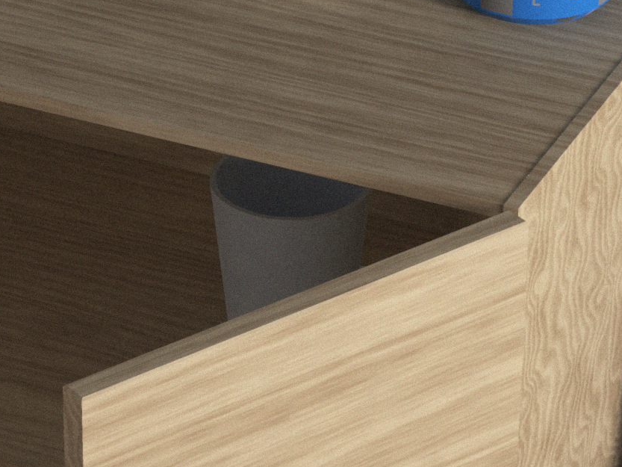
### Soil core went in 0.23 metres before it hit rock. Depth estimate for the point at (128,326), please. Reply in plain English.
2.04 metres.

